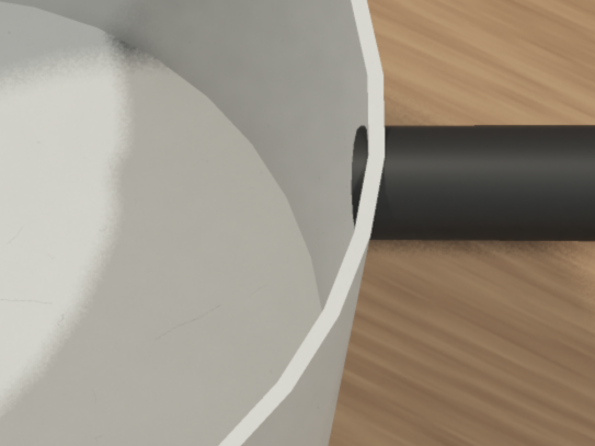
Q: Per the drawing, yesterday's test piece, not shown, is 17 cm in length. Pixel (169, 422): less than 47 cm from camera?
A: No.
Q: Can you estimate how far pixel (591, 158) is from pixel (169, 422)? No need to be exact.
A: 14 cm.
